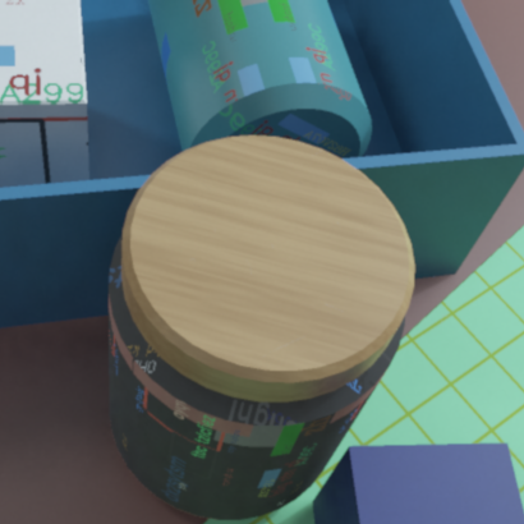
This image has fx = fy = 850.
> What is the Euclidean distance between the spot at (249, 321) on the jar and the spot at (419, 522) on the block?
approx. 84 mm
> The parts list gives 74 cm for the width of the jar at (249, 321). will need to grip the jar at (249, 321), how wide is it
About 74 mm, going by the photo. Is 74 cm a typo?
